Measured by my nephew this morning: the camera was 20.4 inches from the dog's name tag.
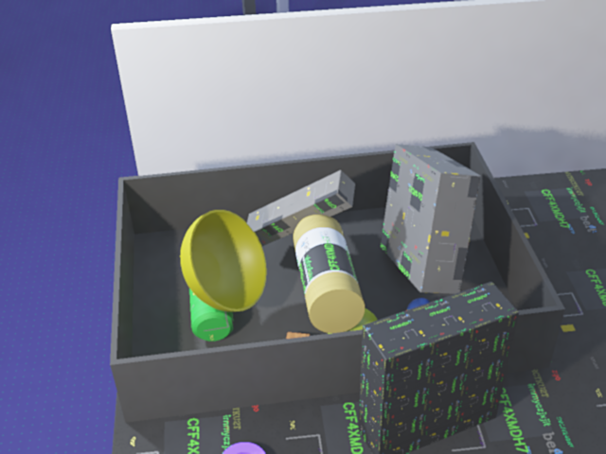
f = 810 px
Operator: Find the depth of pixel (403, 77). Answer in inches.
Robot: around 63.6 inches
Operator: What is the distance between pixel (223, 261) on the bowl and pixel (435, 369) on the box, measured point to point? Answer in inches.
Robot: around 15.7 inches
